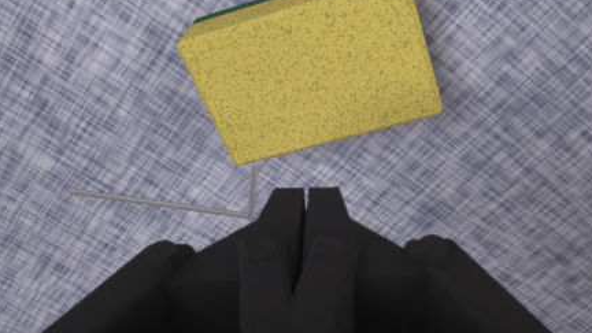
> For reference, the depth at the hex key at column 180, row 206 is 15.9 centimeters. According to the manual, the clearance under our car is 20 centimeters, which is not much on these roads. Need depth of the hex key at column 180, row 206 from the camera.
From what you told me, 15.9 centimeters.
